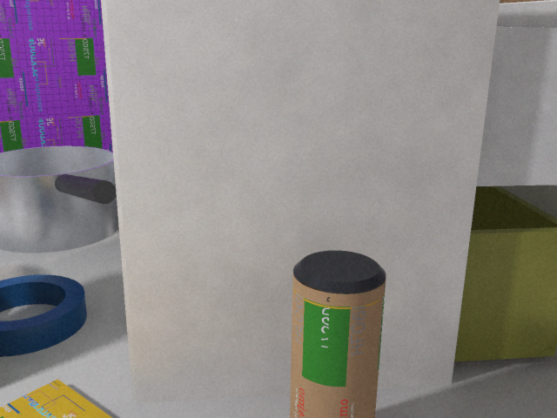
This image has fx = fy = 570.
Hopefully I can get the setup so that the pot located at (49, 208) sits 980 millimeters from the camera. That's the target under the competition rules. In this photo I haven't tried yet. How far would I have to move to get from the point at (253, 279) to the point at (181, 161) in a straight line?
97 millimeters
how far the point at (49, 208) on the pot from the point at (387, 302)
436 millimeters
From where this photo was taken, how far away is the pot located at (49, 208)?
665 millimeters
